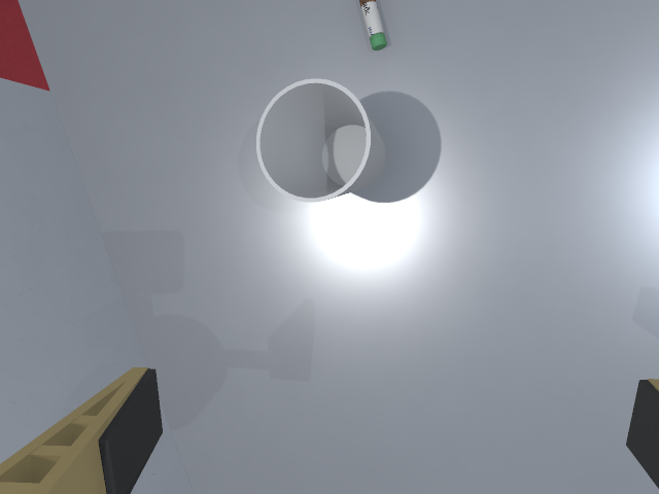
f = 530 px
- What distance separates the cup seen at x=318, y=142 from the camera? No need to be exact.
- about 45 cm
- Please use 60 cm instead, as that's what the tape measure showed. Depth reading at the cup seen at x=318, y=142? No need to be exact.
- 60 cm
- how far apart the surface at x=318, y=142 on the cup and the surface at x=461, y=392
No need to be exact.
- about 32 cm
